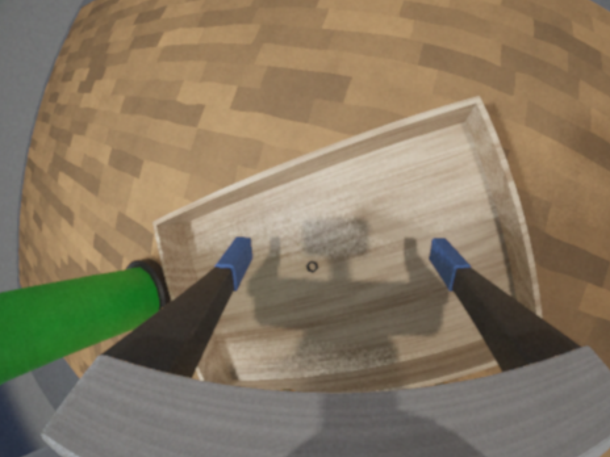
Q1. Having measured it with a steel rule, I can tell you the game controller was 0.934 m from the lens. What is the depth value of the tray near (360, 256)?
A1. 0.237 m

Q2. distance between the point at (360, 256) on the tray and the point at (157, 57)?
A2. 0.392 m

